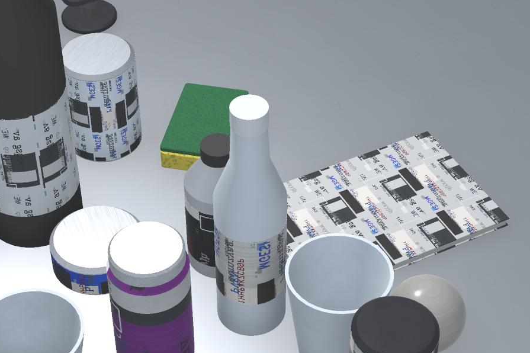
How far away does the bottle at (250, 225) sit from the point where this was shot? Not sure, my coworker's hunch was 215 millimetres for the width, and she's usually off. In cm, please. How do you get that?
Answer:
True span ≈ 5.8 cm
Edges: (214, 215), (286, 215)
Apparent span = 286 − 214 = 72 px
Focal length ≈ 1250 px
Depth = focal length × true span ÷ apparent span = 1250 × 5.8 ÷ 72 = 100.7 cm
